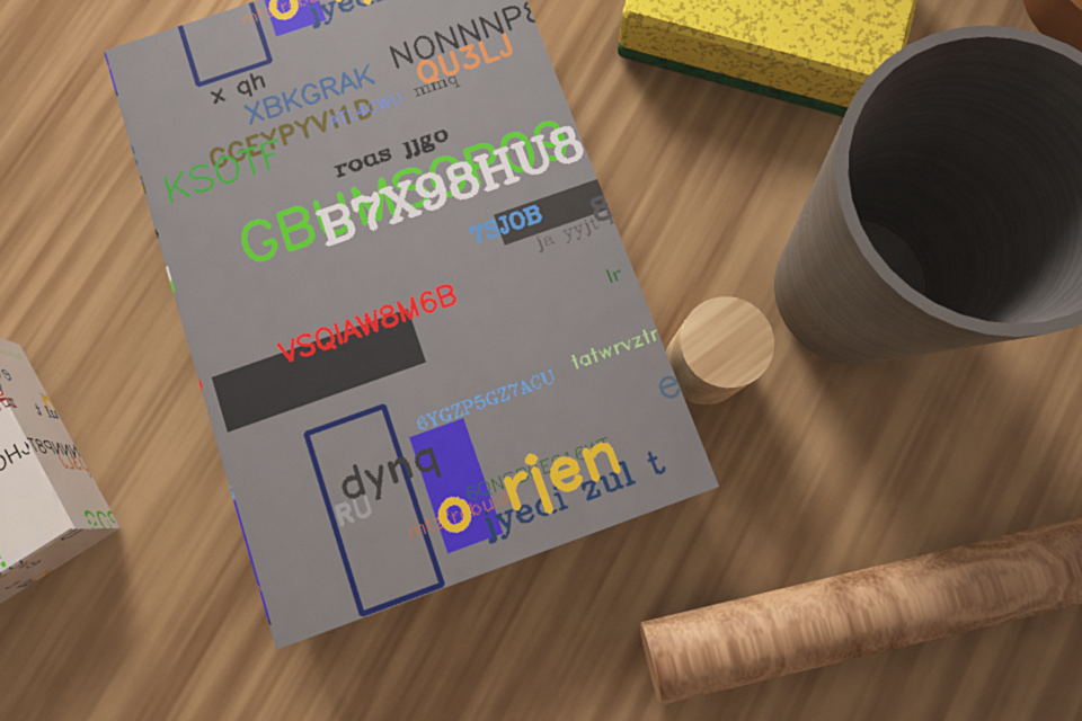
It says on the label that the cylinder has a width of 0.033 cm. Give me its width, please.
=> That 0.033 cm doesn't fit this picture. I'd estimate 0.033 m.
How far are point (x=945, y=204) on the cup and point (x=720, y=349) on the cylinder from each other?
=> about 0.088 m
